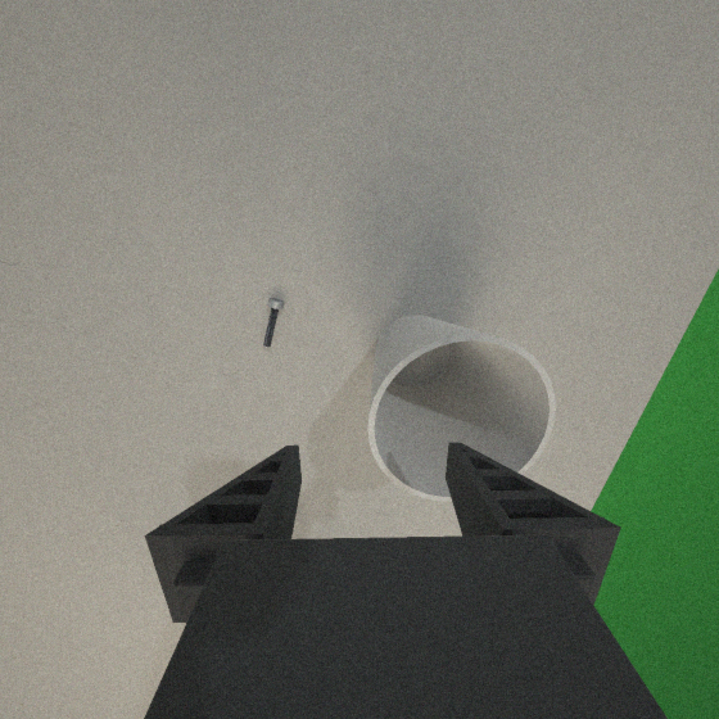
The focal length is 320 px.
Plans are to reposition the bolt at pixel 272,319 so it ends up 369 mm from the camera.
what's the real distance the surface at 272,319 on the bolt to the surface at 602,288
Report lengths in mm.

around 255 mm

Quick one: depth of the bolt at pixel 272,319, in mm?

around 239 mm

